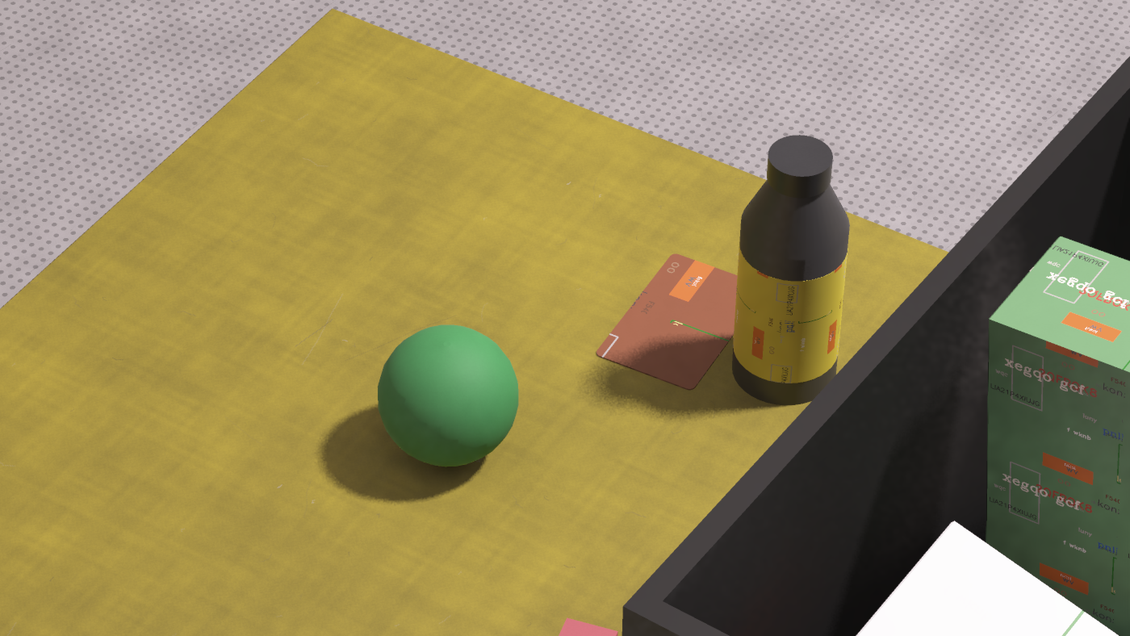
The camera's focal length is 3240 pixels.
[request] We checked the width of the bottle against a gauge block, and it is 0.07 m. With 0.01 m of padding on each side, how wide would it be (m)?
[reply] 0.09 m
